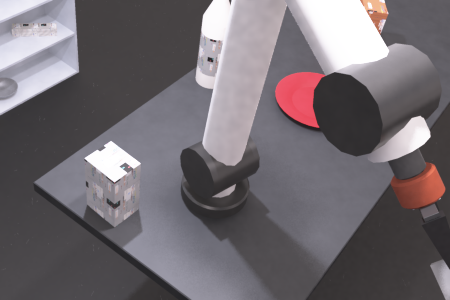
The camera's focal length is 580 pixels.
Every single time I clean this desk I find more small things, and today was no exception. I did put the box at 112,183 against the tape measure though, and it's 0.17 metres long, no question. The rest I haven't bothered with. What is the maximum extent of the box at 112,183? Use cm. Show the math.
Actual size ≈ 17.0 cm (from the question)
No estimate is needed, so the answer is 17.0 cm.
